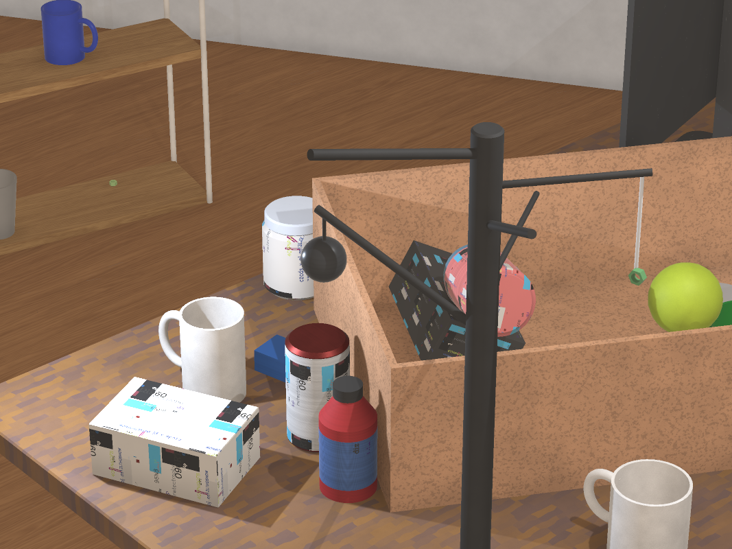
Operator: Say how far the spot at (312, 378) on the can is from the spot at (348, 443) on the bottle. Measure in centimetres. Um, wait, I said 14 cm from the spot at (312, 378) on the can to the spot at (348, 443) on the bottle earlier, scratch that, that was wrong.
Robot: 9 cm
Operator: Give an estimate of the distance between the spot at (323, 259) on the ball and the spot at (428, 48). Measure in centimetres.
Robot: 281 cm
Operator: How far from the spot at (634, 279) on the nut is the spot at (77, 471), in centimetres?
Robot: 68 cm
